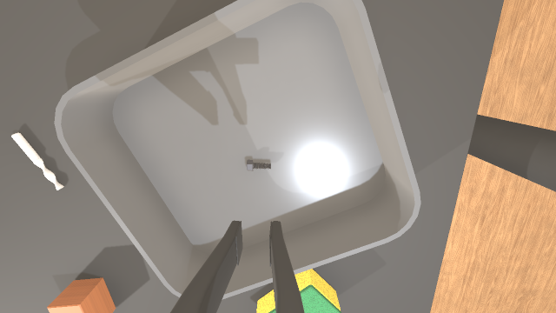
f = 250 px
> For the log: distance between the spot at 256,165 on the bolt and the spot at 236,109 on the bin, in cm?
6.9
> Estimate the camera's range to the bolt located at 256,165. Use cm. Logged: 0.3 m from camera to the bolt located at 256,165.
30
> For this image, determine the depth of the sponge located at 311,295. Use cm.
32.5
